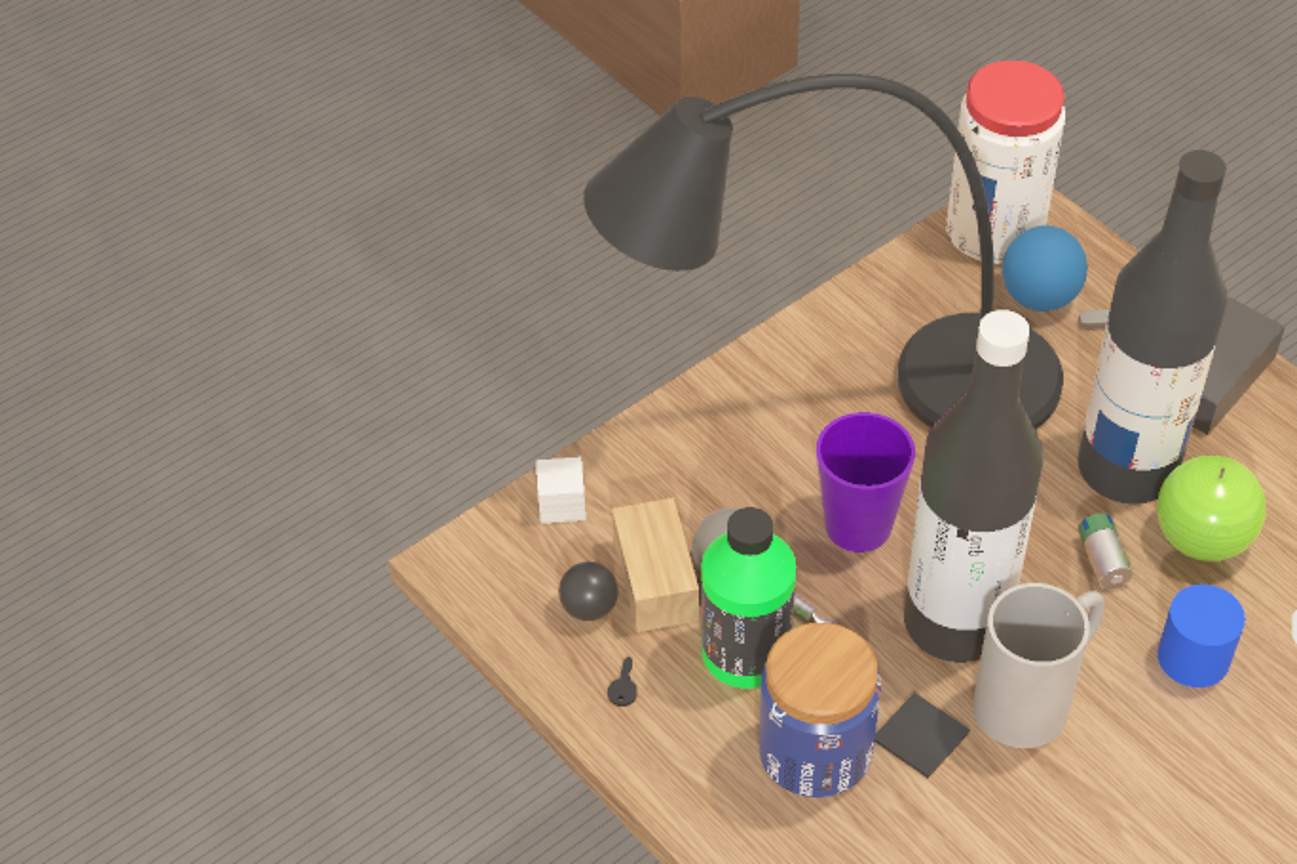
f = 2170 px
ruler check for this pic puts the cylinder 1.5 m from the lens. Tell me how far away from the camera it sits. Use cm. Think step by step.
Depth = 150.0 cm (your figure)
There's nothing to calculate: the depth is 150.0 cm.
